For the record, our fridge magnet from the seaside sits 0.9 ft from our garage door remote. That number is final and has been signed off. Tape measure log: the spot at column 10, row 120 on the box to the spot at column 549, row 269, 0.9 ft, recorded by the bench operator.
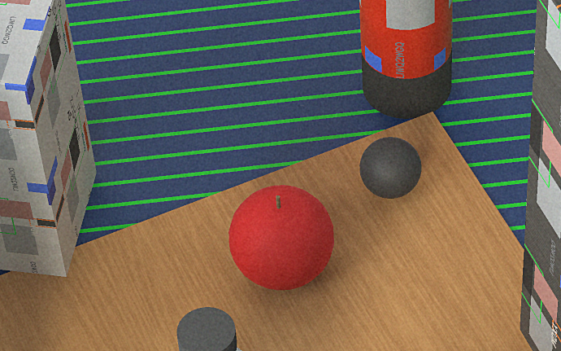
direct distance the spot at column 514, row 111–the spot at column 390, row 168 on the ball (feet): 0.3
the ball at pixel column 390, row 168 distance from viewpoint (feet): 3.9
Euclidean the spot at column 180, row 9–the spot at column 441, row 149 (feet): 0.6
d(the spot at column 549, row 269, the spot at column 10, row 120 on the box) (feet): 0.9
